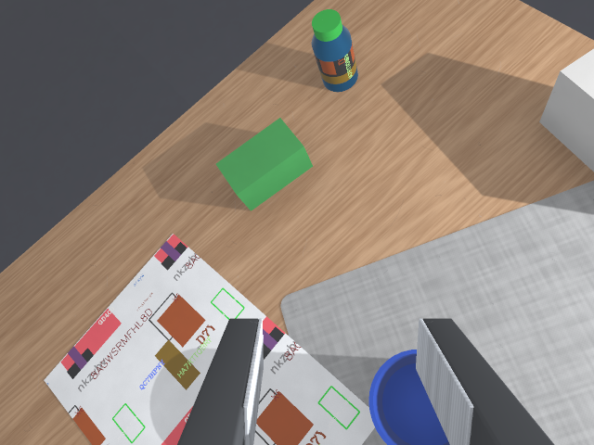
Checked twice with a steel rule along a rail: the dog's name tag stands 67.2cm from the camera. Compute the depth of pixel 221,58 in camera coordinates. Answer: Relative to the camera, pixel 221,58 sits at a depth of 178.5cm.
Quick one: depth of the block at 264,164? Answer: The camera is separated from the block at 264,164 by 48.9cm.
